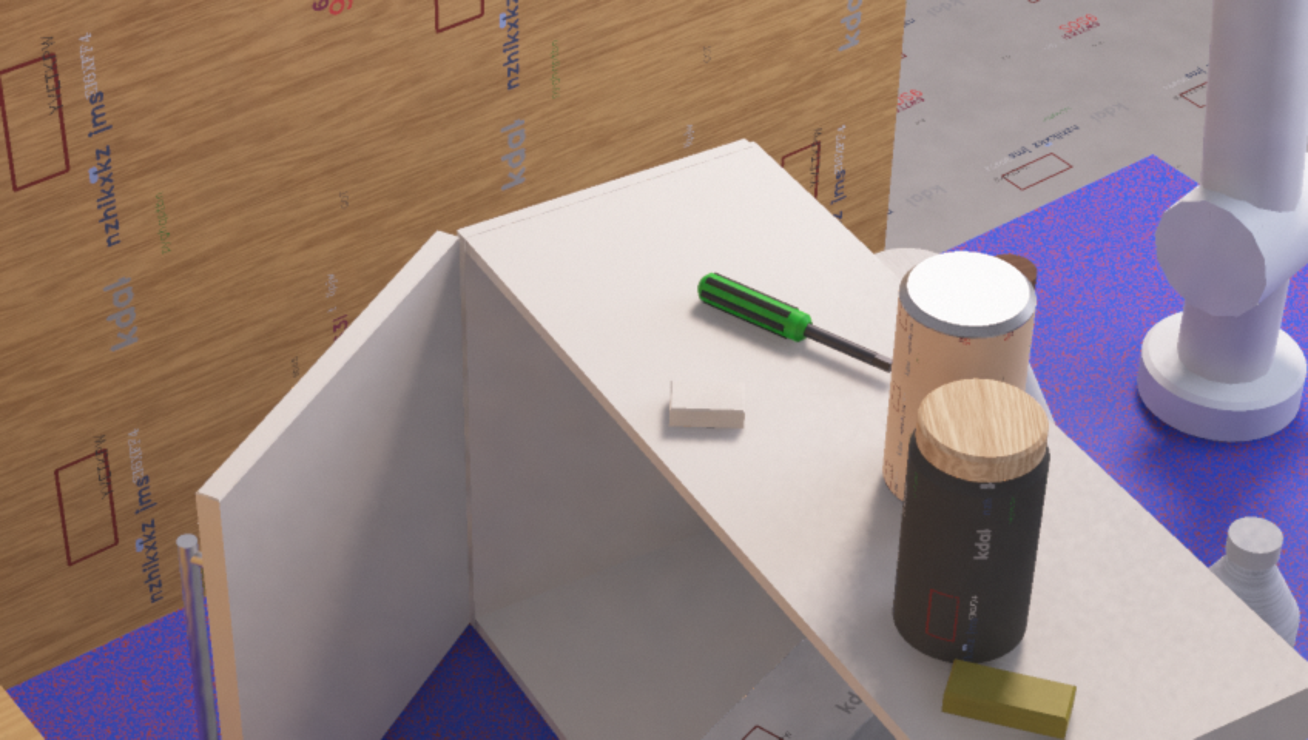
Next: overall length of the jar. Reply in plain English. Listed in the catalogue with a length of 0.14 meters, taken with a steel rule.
The overall length of the jar works out to 0.14 meters.

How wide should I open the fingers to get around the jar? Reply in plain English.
In reality, the jar is 0.06 meters wide.

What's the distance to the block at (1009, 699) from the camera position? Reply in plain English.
The distance between the lens and the block at (1009, 699) is 1.36 meters.

